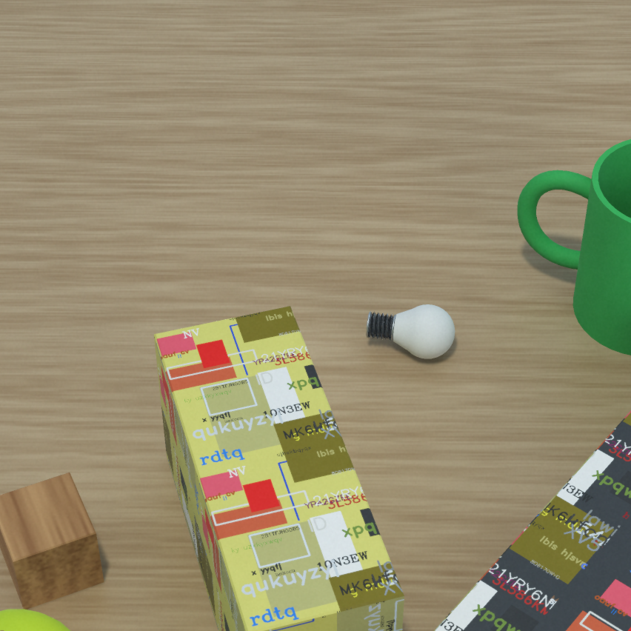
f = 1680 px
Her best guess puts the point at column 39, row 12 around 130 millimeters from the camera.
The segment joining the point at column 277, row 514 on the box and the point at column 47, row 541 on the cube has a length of 116 millimeters.
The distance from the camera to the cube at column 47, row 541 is 735 millimeters.
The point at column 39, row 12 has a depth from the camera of 1071 millimeters.
